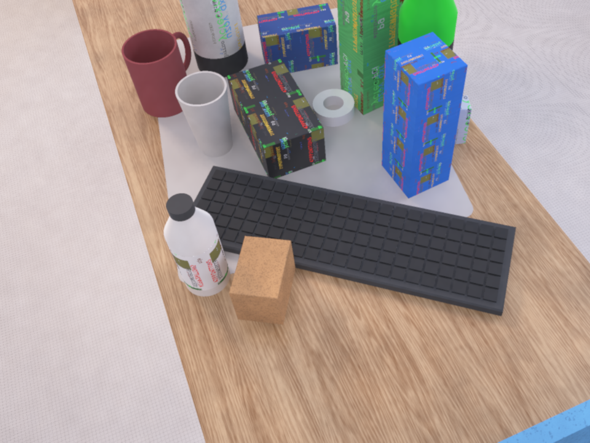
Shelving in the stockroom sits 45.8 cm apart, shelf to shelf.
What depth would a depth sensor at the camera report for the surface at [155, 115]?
Roughly 100.5 cm from the viewpoint.
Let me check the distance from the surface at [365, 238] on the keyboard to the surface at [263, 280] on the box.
About 16 cm.
